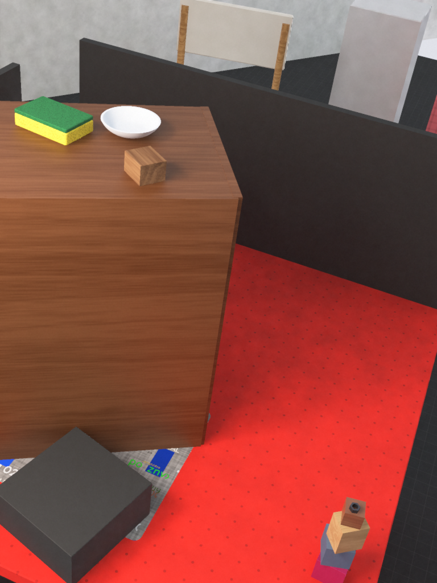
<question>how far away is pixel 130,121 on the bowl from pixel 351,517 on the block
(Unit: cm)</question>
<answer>65.6 centimeters</answer>
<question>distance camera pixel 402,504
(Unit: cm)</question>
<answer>211.4 centimeters</answer>
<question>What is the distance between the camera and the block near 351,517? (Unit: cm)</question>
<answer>103.2 centimeters</answer>
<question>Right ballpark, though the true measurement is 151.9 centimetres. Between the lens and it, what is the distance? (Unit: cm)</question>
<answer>151.9 centimeters</answer>
